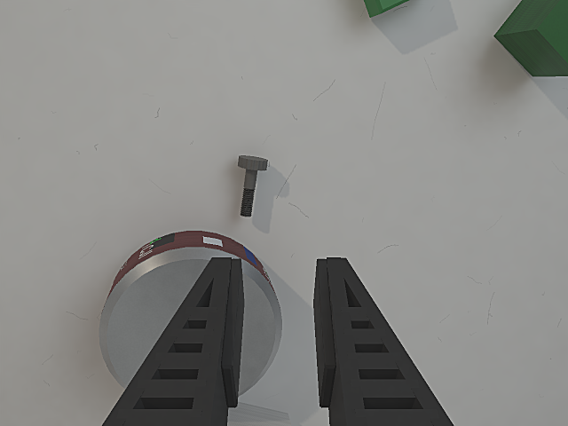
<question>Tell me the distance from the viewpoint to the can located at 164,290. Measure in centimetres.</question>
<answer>21.5 cm</answer>
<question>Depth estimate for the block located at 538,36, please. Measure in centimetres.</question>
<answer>22.3 cm</answer>
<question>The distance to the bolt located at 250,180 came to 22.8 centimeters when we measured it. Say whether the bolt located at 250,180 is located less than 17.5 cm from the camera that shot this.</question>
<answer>no</answer>
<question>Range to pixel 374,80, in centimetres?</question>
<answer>23.7 cm</answer>
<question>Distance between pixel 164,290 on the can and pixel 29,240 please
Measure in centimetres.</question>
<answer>7.3 cm</answer>
